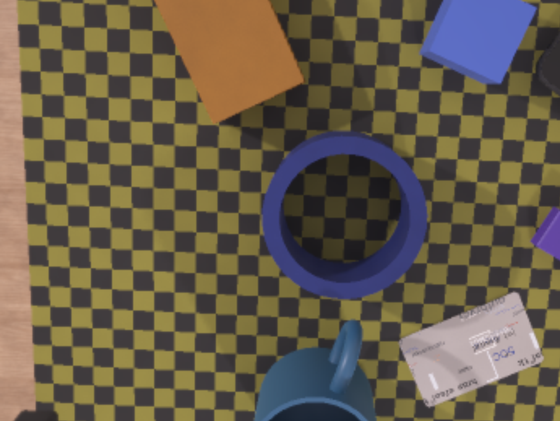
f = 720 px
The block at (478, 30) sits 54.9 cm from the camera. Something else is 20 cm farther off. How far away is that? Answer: 74.9 cm
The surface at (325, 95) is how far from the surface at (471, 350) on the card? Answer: 26.9 cm
